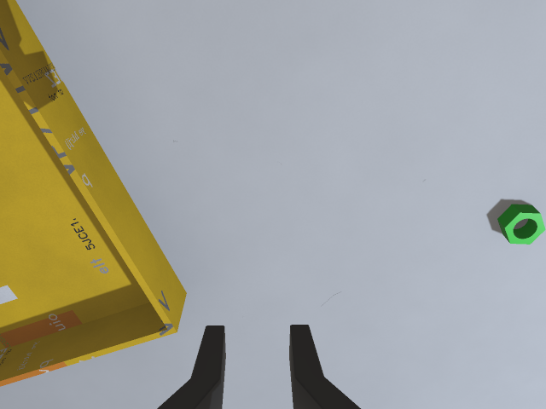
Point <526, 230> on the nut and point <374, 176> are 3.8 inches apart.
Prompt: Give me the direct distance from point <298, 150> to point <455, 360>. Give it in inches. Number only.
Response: 7.6

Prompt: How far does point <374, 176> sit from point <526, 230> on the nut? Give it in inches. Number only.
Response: 3.8

